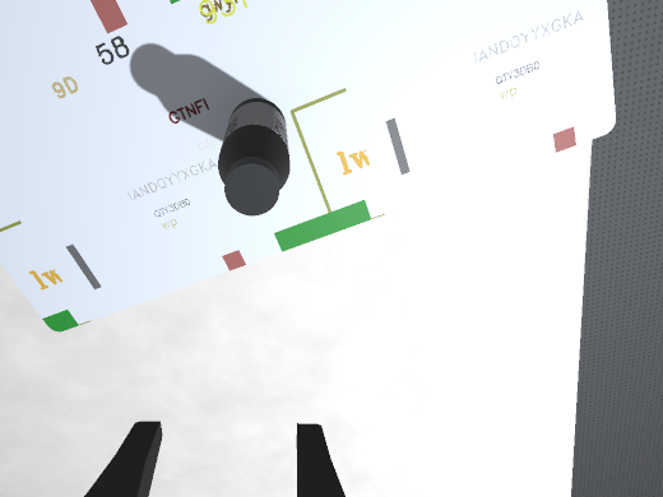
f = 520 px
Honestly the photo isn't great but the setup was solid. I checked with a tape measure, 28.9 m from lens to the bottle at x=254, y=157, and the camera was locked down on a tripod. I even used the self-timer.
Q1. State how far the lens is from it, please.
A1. It looks closer to 28.9 centimeters, so I'd double-check that 28.9 m.

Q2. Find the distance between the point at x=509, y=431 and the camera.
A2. 58.6 centimeters

